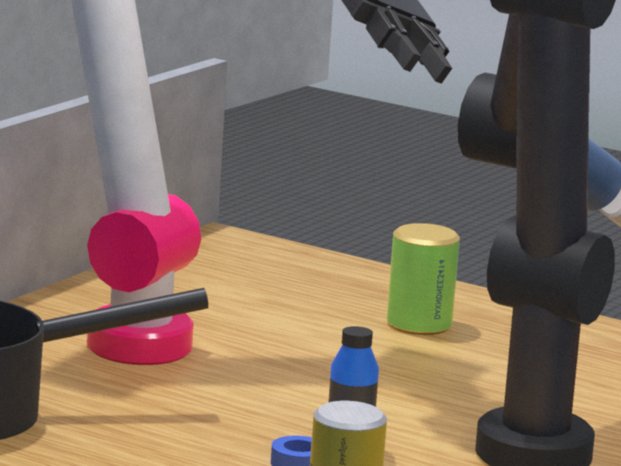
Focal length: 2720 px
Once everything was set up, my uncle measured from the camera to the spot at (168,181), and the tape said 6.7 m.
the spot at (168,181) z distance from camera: 6.7 m.
